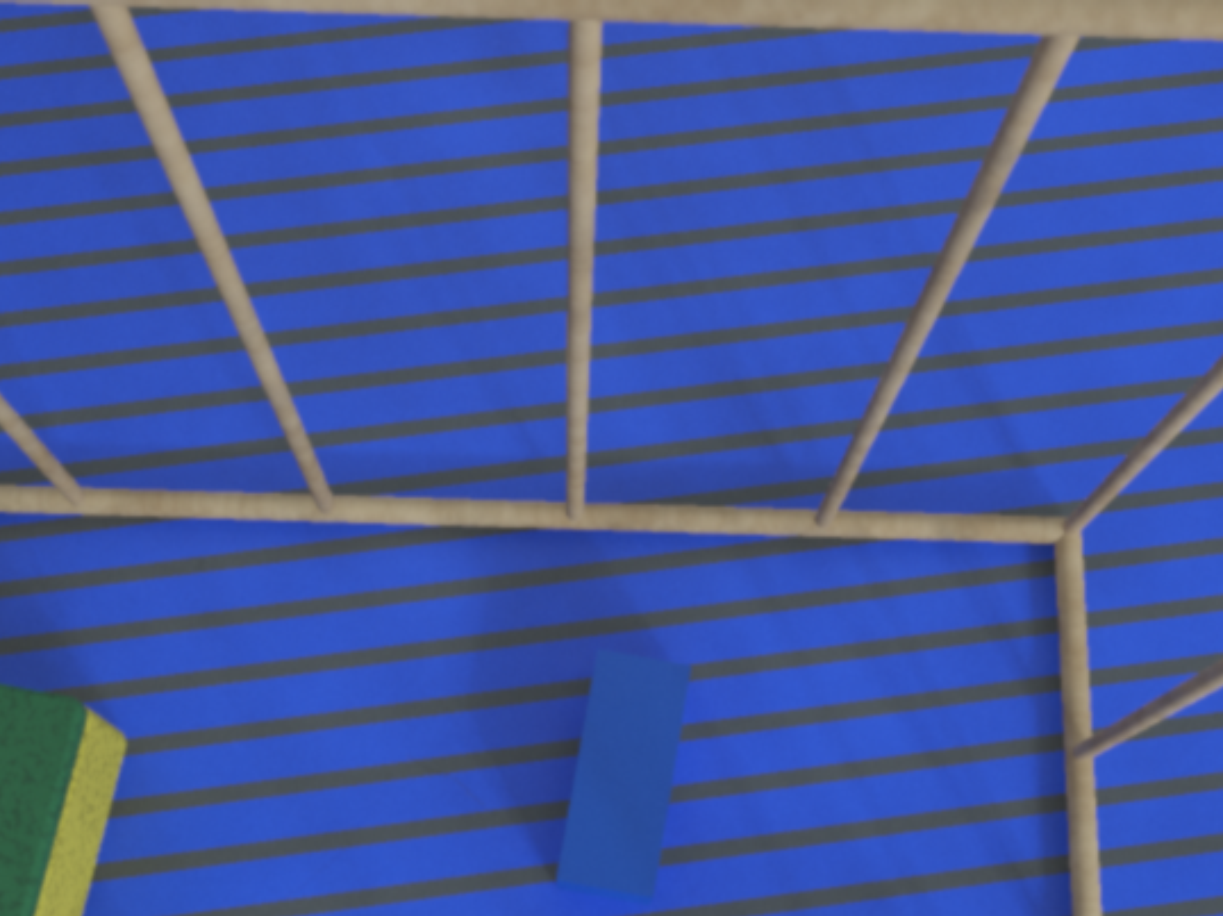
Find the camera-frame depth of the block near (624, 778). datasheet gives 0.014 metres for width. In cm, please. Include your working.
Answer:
True span = 1.4 cm (given)
Edges: (578, 769), (672, 785)
Apparent span = sqrt((672 - 578)^2 + (785 - 769)^2) = 95 px
Focal length ≈ 1750 px
Distance from the camera = focal length * true span / apparent span = 1750 * 1.4 / 95 = 25.8 cm
